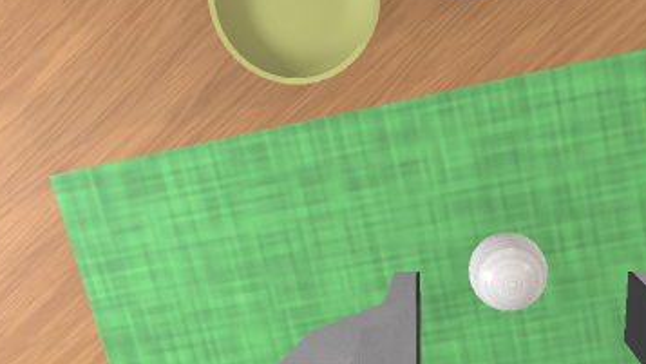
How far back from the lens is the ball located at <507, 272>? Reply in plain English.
I'd say 267 mm.

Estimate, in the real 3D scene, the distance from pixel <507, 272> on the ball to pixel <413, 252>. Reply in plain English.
Roughly 61 mm.

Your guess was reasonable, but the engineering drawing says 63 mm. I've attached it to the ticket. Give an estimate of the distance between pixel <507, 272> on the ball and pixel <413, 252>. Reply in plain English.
It comes to 63 mm.

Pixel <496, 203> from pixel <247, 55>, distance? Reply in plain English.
I get 155 mm.

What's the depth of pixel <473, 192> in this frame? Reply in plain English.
311 mm.

